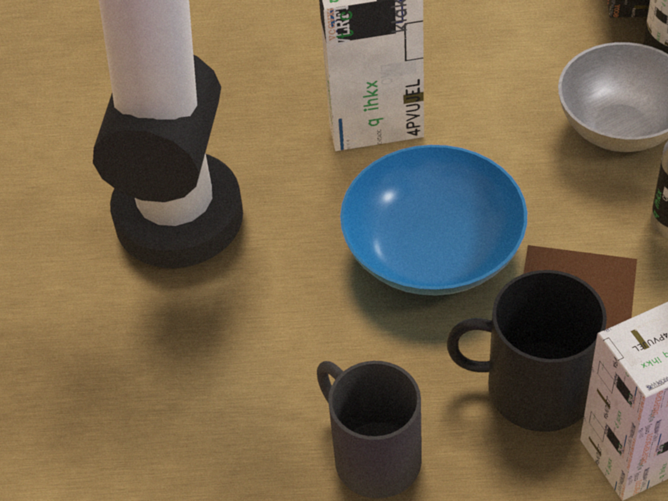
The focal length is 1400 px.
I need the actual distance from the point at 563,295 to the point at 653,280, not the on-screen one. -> 0.143 m.
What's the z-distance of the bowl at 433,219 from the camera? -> 1.34 m.
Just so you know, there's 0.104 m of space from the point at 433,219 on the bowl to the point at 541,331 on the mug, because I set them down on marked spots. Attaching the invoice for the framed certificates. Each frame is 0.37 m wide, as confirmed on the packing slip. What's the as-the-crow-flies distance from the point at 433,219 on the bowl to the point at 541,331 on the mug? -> 0.104 m.
